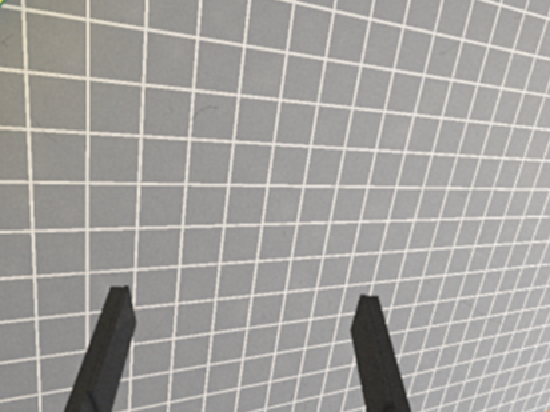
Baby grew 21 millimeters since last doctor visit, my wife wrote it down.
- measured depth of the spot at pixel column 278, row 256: 178 millimeters
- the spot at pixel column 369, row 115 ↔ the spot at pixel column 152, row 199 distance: 93 millimeters
